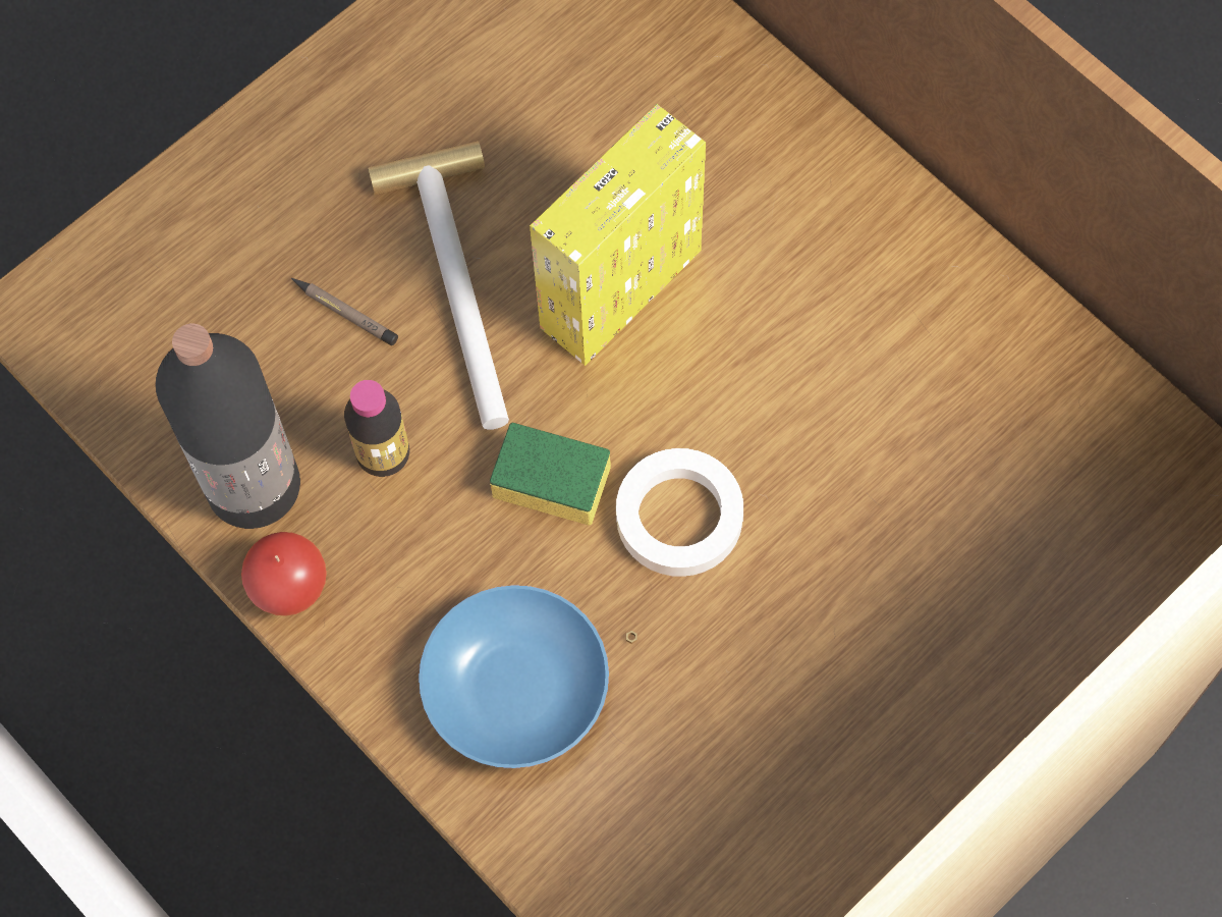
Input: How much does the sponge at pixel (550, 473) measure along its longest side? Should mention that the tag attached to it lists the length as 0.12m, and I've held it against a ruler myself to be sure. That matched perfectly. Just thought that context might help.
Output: 0.12m.
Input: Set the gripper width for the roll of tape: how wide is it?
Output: Roughly 0.14m.
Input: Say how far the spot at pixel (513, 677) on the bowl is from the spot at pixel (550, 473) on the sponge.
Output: Roughly 0.22m.
